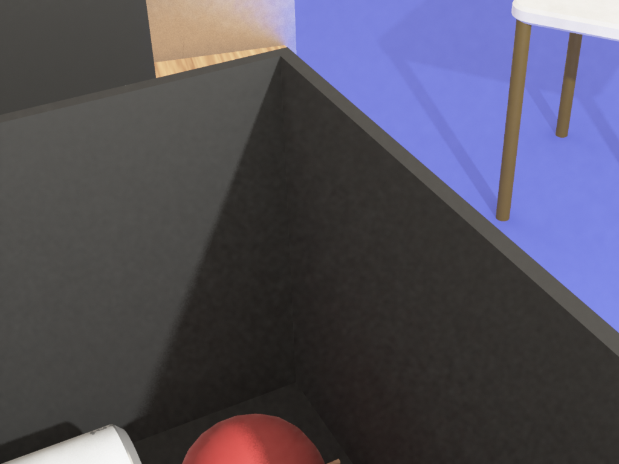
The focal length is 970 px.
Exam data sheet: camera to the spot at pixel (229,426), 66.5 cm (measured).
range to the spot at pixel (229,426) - 66.5 cm
